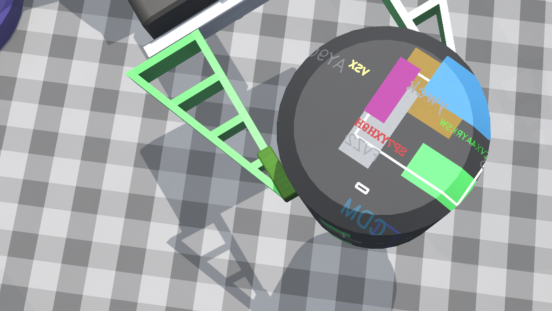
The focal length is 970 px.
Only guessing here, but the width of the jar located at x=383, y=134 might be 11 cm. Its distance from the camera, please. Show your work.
Physical size ≈ 6.7 cm
Edge pixels: (299, 195), (468, 65)
Apparent size = √((468 − 299)² + (195 − 65)²) = 213 px
Distance from the camera = focal length × physical size / apparent size = 970 × 6.7 / 213 = 30.5 cm
